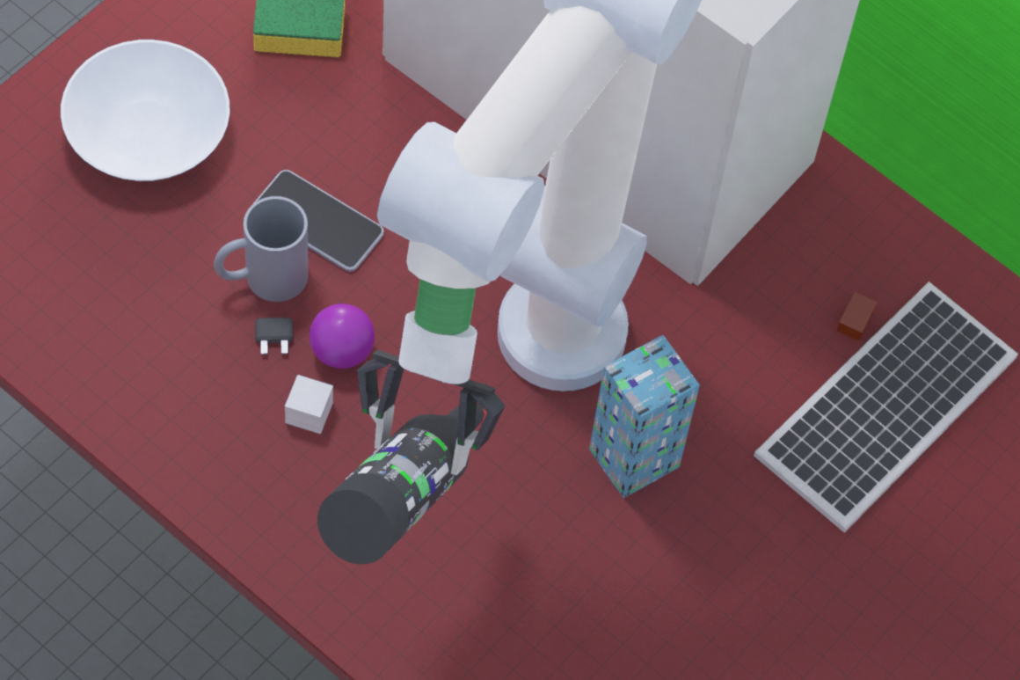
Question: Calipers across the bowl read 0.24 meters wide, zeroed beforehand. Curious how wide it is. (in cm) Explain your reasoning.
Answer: Real span: about 24.0 cm (as stated)
Answer: 24.0 cm
